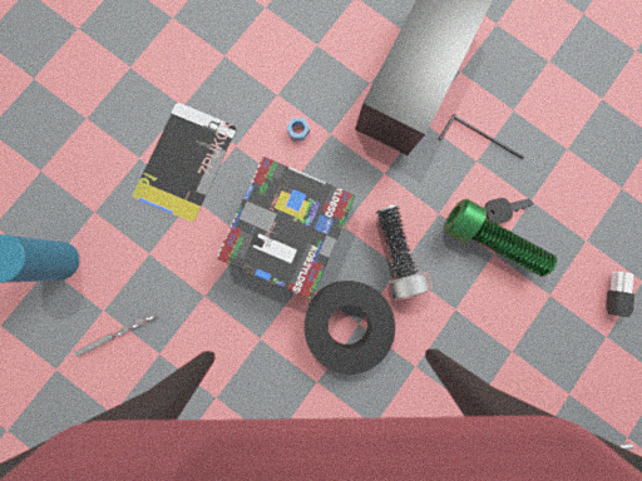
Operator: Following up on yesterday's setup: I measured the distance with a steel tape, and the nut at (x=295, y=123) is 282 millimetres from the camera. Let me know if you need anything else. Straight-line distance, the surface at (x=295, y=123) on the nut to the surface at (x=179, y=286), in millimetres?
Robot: 159 millimetres.
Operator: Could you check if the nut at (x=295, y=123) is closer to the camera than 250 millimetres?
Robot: No.
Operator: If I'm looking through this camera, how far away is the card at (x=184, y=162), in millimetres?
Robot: 281 millimetres.
